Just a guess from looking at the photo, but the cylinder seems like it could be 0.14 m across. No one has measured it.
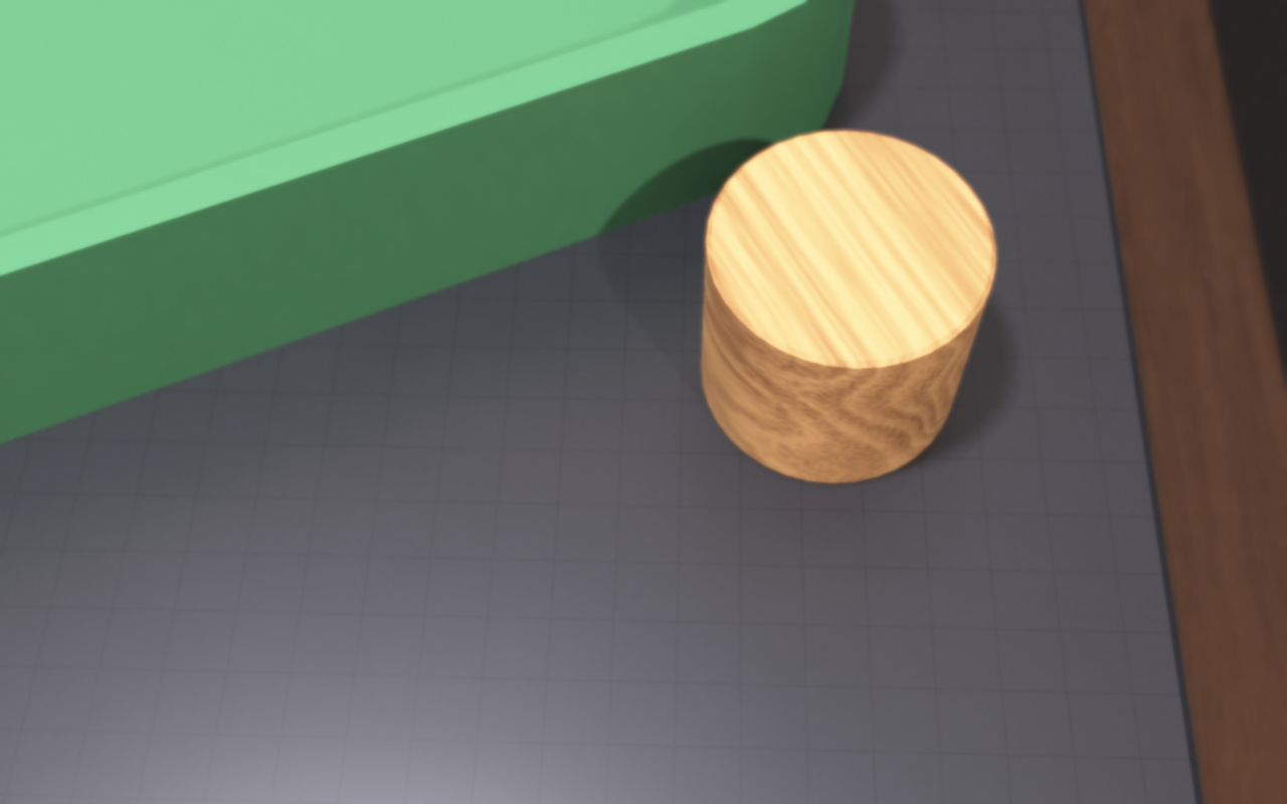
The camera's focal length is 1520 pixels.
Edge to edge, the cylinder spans 0.044 m.
